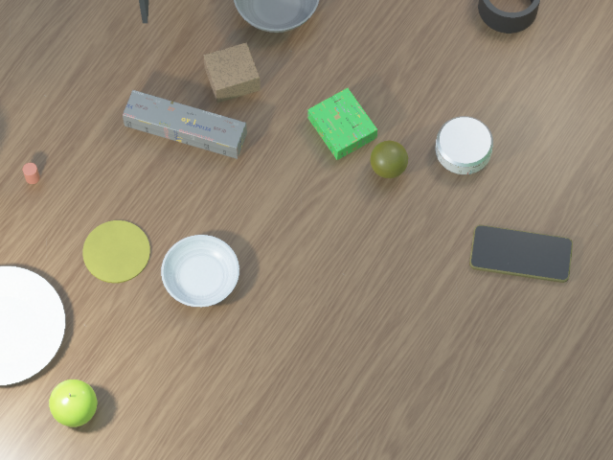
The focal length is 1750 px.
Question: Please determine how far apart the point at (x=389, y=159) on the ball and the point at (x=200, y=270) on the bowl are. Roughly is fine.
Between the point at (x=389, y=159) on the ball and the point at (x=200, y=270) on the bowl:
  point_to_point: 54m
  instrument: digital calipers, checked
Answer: 54m can't be right. It looks like about 0.3m.

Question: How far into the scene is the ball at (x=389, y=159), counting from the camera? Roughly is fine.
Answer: 2.6m

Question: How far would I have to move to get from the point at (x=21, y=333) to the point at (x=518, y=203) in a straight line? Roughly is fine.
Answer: 0.8m

